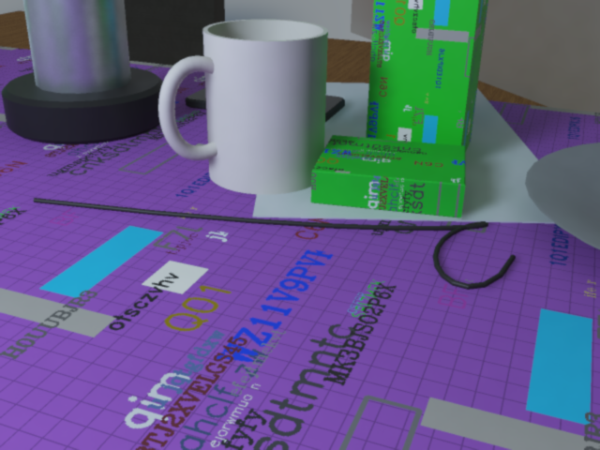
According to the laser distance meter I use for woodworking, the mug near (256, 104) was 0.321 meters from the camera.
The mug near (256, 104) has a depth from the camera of 0.321 meters.
